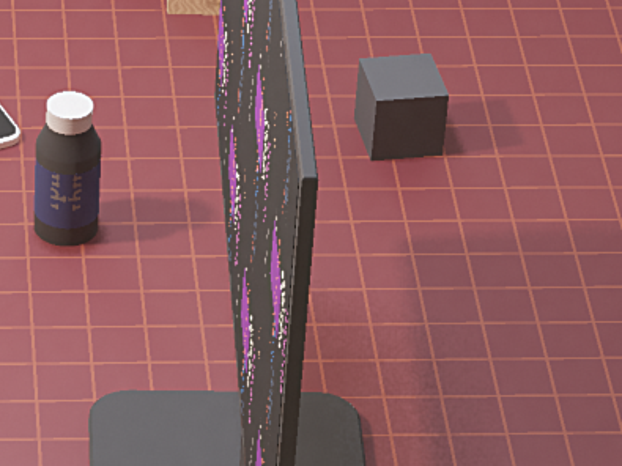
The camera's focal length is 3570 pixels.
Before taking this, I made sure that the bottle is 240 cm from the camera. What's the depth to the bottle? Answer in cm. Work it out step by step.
Distance from the camera: about 240.0 cm (from the question)
Answer: 240.0 cm
